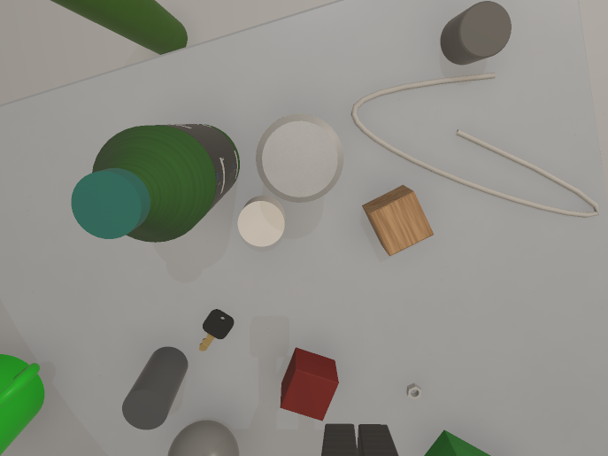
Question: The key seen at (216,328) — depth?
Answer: 0.435 meters.

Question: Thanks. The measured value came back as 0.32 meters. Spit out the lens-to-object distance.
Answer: 0.32 meters.

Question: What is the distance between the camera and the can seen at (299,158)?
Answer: 0.199 meters.

